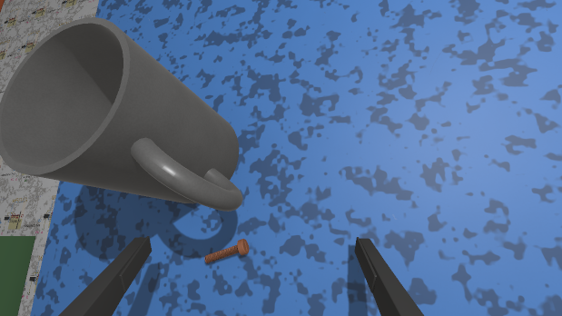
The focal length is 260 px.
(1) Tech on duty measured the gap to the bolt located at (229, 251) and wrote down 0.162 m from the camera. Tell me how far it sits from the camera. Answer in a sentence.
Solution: The depth is 0.162 m.
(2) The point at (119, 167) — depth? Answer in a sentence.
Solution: That's 0.108 m.
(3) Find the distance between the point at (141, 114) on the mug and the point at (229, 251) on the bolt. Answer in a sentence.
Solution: I get 0.098 m.
